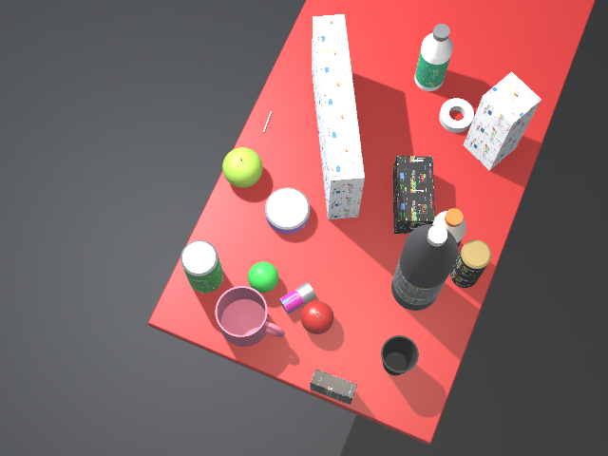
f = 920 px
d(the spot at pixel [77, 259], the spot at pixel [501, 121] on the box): 147cm
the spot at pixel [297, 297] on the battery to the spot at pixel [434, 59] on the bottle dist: 52cm
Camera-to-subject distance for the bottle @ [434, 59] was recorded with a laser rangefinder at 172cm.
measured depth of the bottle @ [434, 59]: 172cm
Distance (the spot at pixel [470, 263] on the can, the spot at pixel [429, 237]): 20cm
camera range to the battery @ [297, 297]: 166cm
